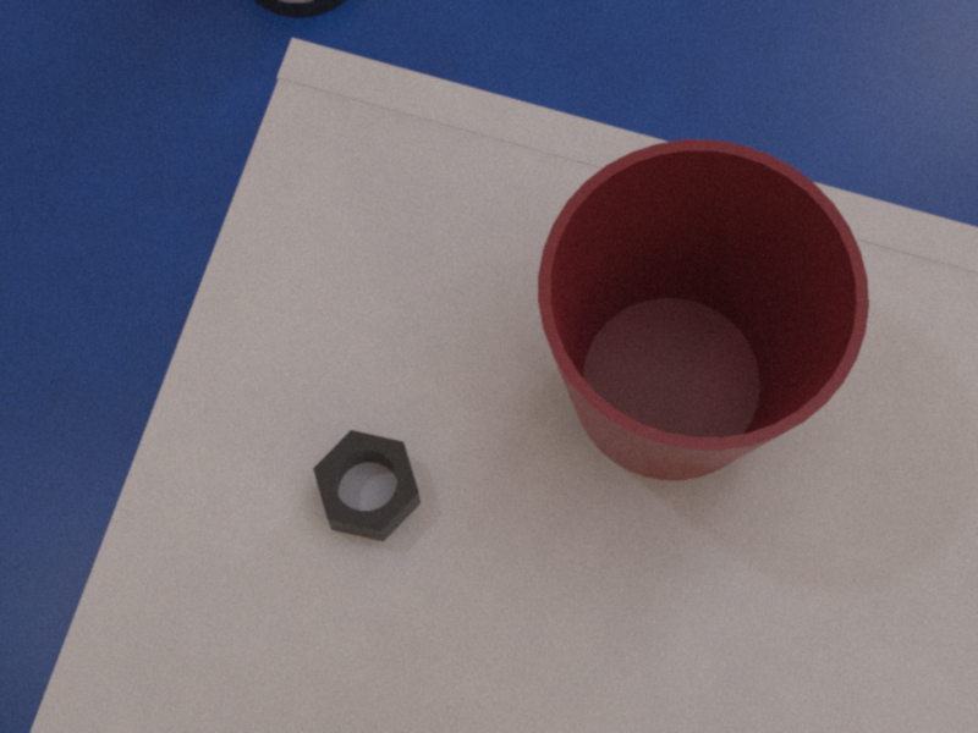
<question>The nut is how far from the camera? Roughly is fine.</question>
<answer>I'd estimate 47cm.</answer>
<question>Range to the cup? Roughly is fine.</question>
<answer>I'd say 49cm.</answer>
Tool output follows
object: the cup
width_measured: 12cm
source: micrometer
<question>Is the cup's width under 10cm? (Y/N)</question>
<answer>N.</answer>
